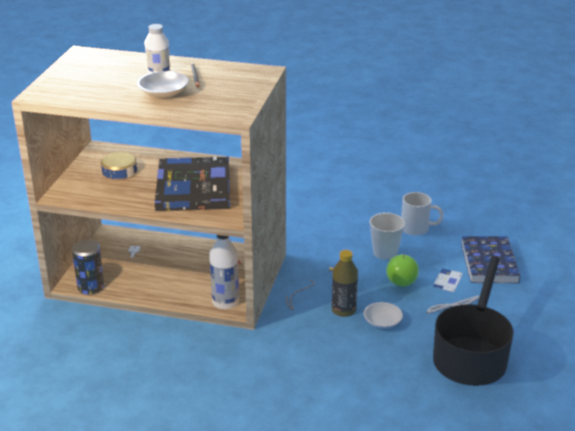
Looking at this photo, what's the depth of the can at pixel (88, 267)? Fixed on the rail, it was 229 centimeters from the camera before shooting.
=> According to the information above, 229 centimeters.
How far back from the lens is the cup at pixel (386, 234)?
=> That's 244 centimeters.
